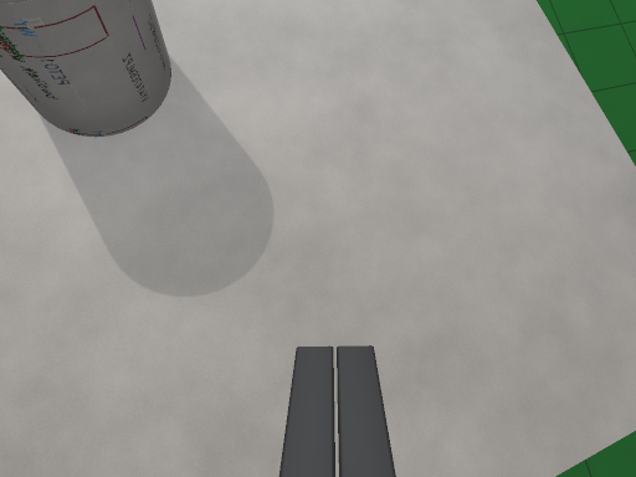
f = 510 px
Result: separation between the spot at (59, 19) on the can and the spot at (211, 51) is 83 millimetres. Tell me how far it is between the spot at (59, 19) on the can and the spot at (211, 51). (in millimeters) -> 83 millimetres.
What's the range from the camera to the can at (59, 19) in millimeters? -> 129 millimetres.
